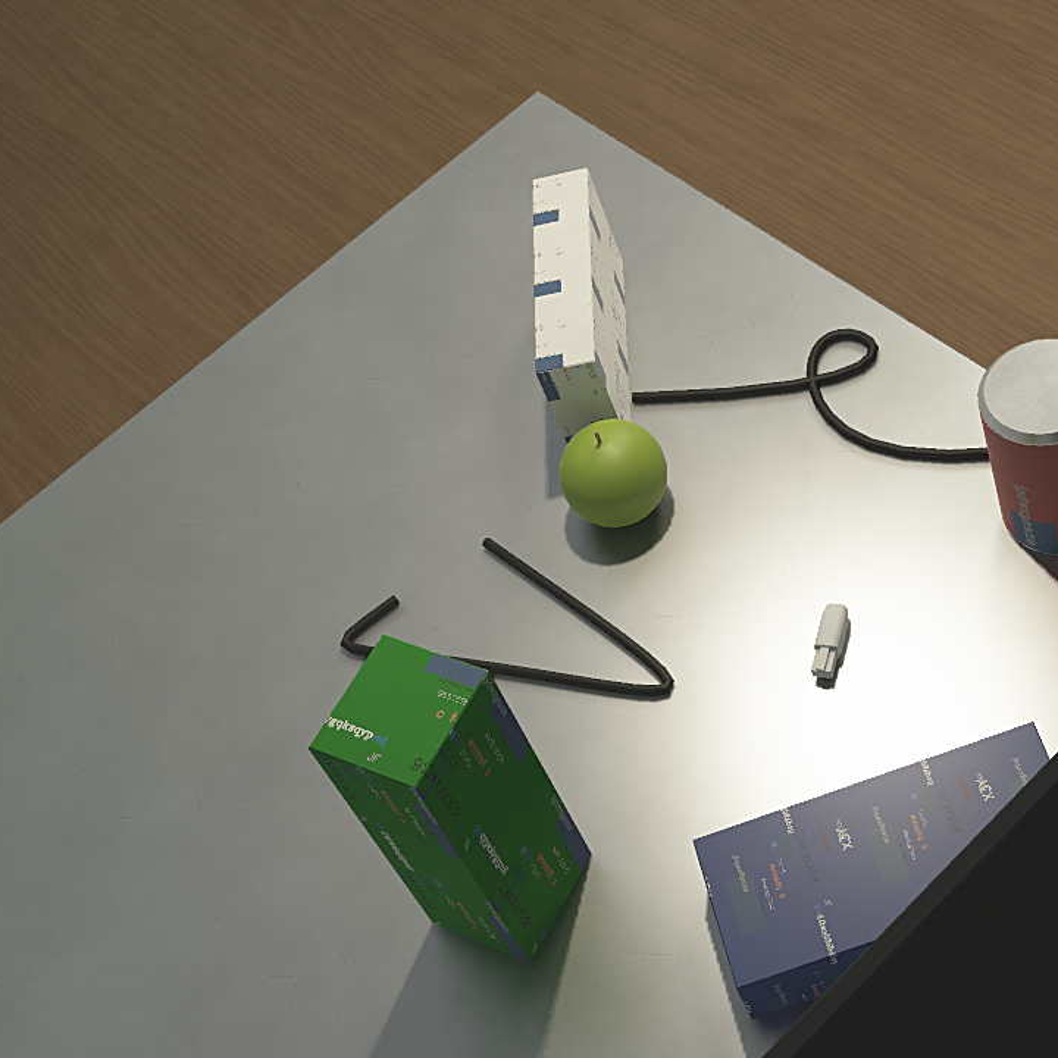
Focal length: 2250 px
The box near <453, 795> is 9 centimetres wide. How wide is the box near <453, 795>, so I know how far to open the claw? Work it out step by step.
True span = 9.0 cm (as stated)
There's nothing to calculate: the width is 9.0 cm.
